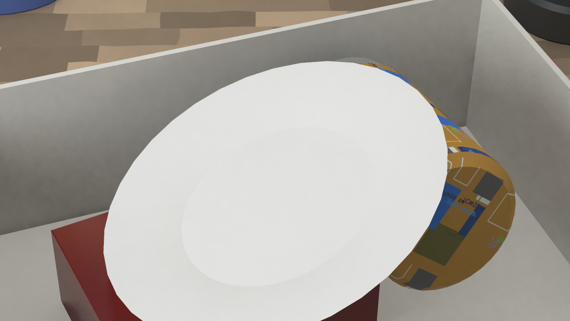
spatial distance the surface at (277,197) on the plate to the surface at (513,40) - 217 mm
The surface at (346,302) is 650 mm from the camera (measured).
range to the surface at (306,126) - 763 mm
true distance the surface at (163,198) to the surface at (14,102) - 118 mm
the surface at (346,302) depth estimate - 650 mm
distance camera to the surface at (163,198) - 756 mm
